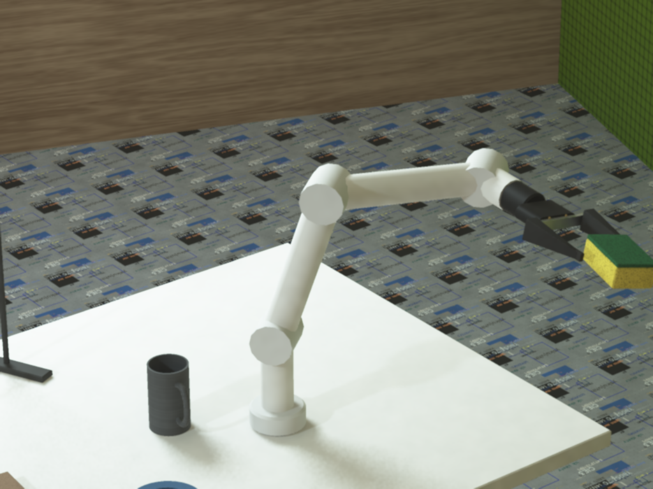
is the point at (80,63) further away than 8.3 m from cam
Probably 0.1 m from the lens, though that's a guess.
No.

